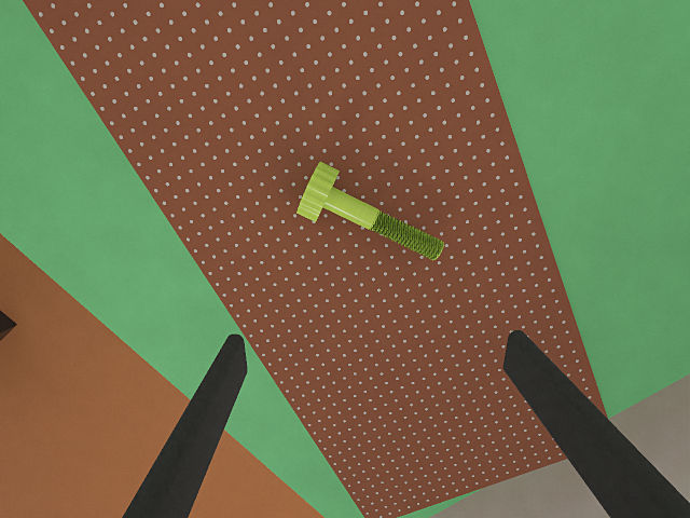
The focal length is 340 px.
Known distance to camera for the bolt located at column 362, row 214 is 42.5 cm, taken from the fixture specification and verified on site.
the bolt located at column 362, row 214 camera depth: 42.5 cm
